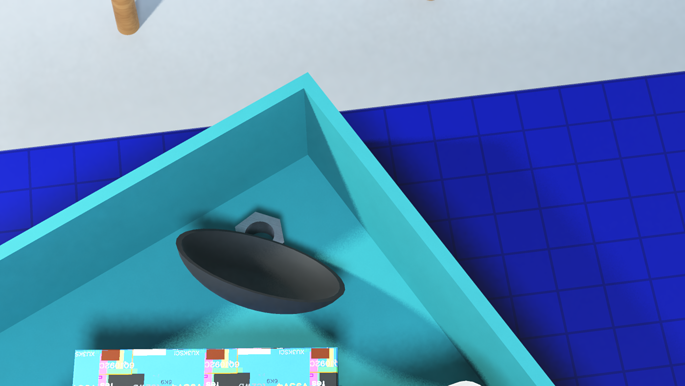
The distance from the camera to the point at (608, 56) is 206 centimeters.
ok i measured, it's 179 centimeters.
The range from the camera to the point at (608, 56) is 179 centimeters.
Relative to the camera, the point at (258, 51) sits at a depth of 180 centimeters.
